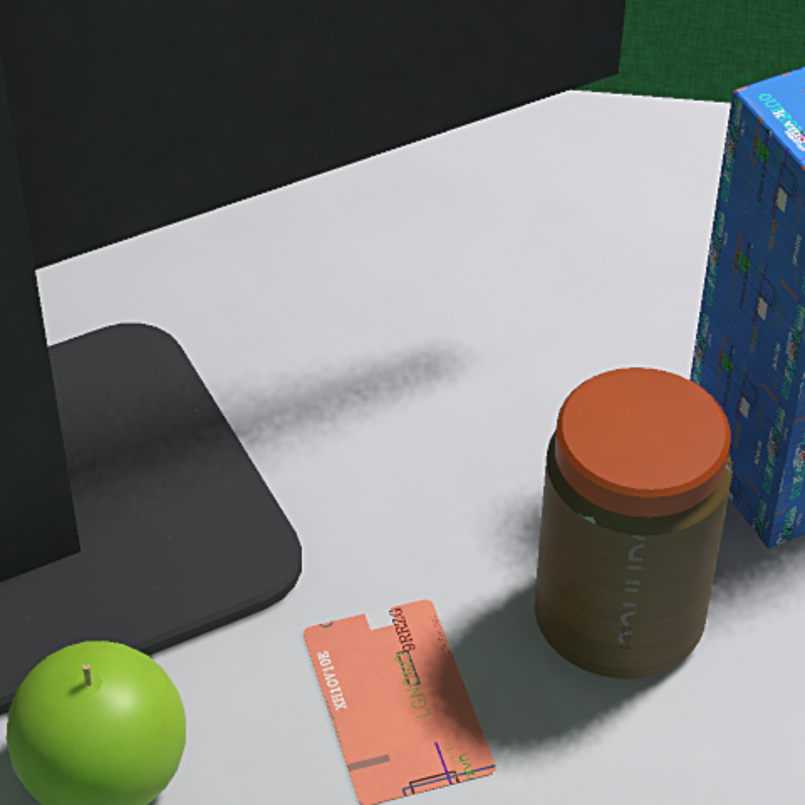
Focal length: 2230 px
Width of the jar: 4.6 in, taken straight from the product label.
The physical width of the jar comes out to 4.6 in.
